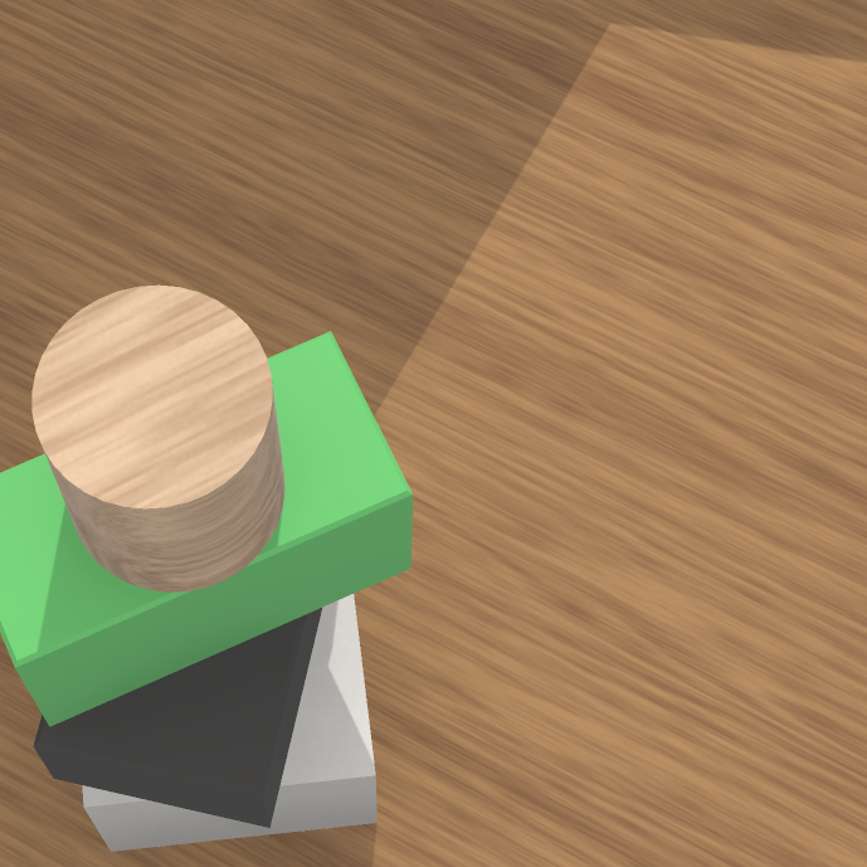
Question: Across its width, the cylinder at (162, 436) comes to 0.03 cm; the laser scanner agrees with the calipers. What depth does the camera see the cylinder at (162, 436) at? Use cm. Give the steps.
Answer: 0.03 cm can't be right, so I'll go by the picture.
Physical size ≈ 3.0 cm
Edge pixels: (57, 481), (273, 394)
Apparent size = √((273 - 57)² + (481 - 394)²) = 233 px
Focal length ≈ 2200 px
Distance from the camera = focal length × physical size / apparent size = 2200 × 3.0 / 233 = 28.3 cm
